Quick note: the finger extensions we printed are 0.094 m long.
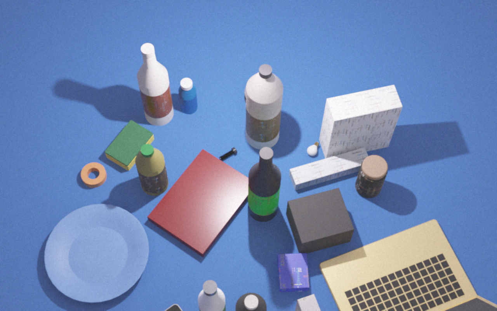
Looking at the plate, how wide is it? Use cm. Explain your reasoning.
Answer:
Depth ≈ 189.5 cm
Edge pixels: (44, 253), (148, 253)
Apparent span = 148 − 44 = 104 px
Focal length ≈ 790 px
Real span = depth × apparent span / focal length = 189.5 × 104 / 790 = 24.9 cm
